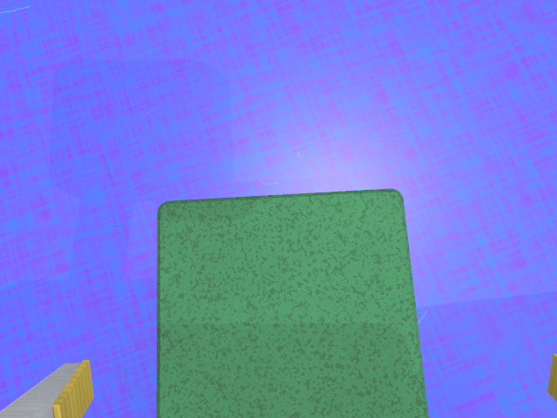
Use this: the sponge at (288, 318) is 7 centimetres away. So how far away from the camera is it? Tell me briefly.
Based on your figure, 7 centimetres.

